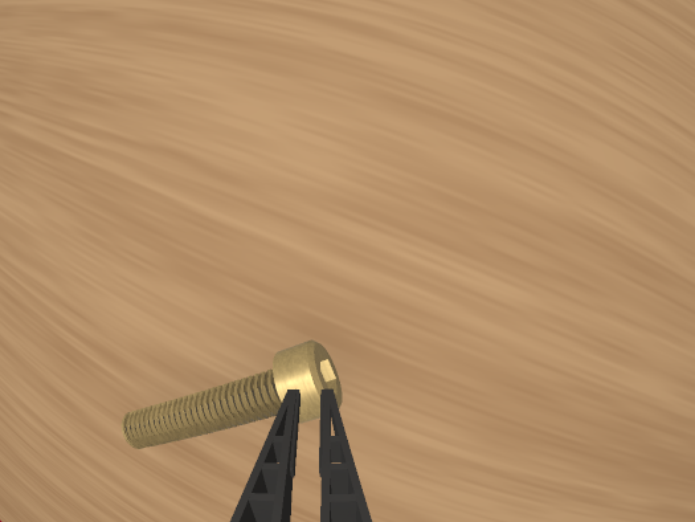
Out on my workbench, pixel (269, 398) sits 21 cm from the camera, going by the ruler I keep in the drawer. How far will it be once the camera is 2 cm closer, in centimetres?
19 cm
